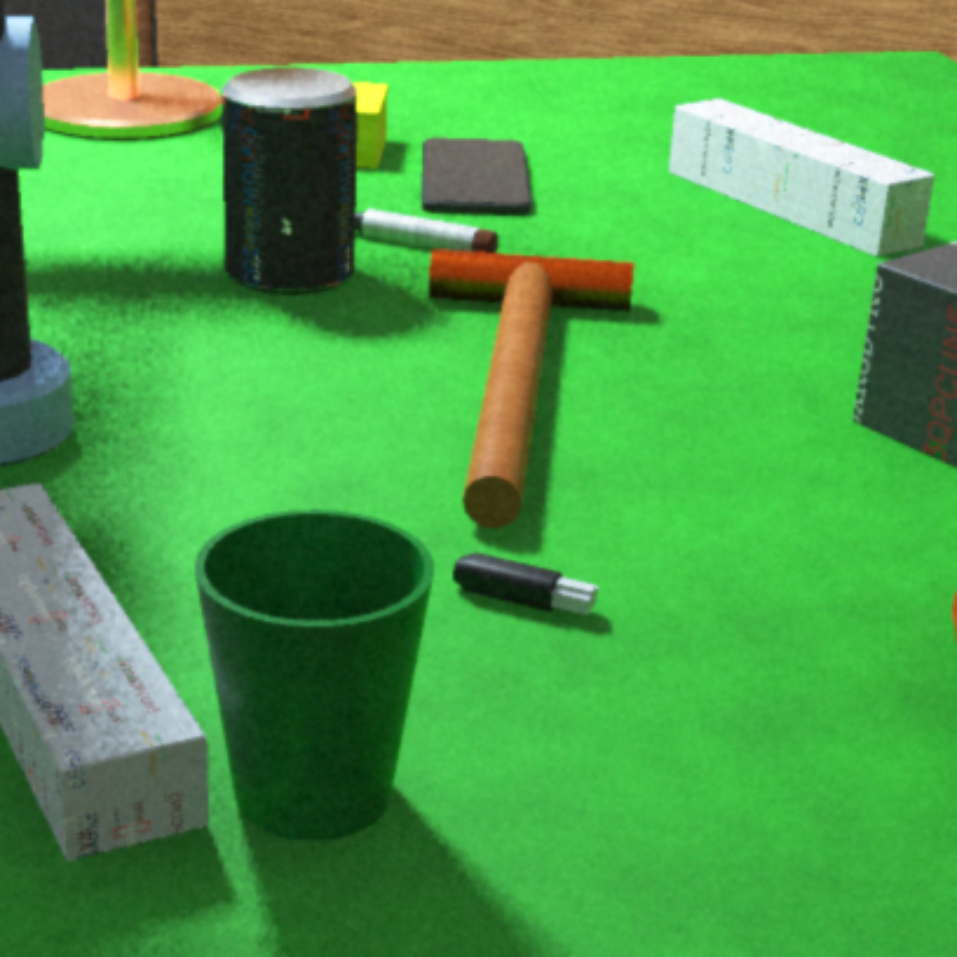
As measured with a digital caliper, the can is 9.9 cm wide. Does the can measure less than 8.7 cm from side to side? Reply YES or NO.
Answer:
NO.
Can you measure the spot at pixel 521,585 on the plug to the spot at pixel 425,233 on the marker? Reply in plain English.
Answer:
Straight-line distance, the spot at pixel 521,585 on the plug to the spot at pixel 425,233 on the marker: 57.8 cm.
